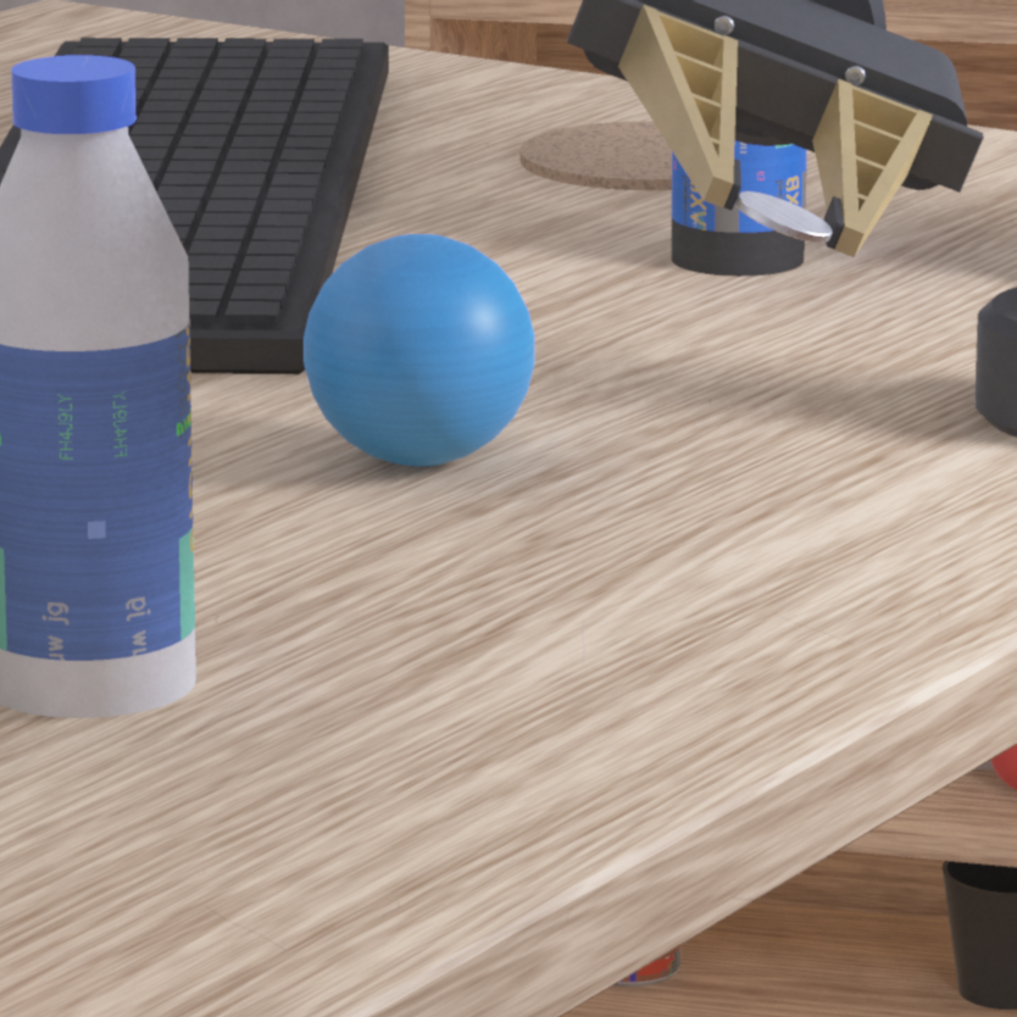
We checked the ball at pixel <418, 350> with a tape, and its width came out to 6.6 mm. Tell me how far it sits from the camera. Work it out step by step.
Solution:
6.6 mm can't be right, so I'll go by the picture.
True size ≈ 6.6 cm
Edges: (307, 321), (531, 377)
Size in the image = √((531 - 307)² + (377 - 321)²) = 231 px
Focal length ≈ 4830 px
Distance from the camera = focal length × true size / size in the image = 4830 × 6.6 / 231 = 138.0 cm
